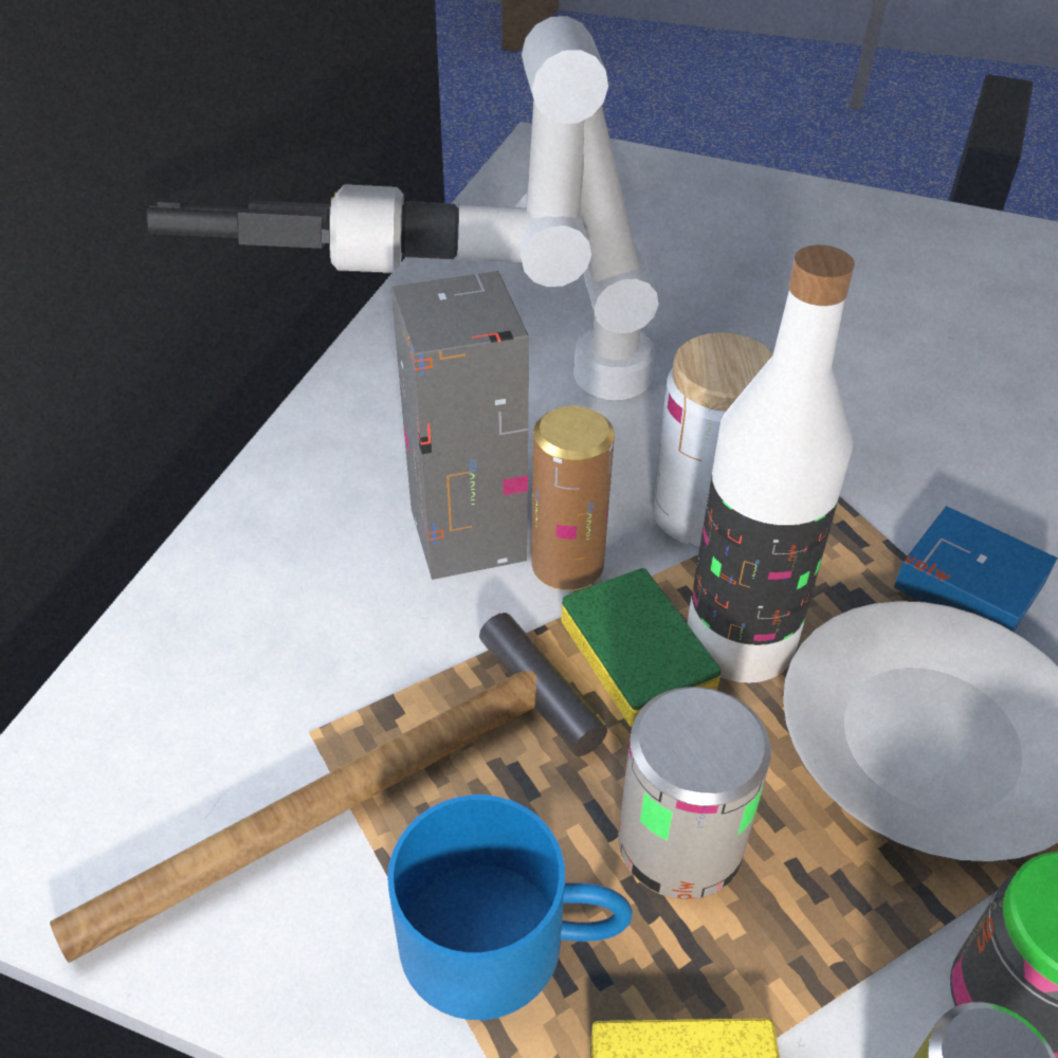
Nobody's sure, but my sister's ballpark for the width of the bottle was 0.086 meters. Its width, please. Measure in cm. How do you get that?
Distance ≈ 65.1 cm
Opposite edges: (716, 445), (843, 480)
Size in pixels = √((843 - 716)² + (480 - 445)²) = 132 px
Focal length ≈ 1140 px
Actual size = distance · size in pixels / focal length = 65.1 · 132 / 1140 = 7.5 cm
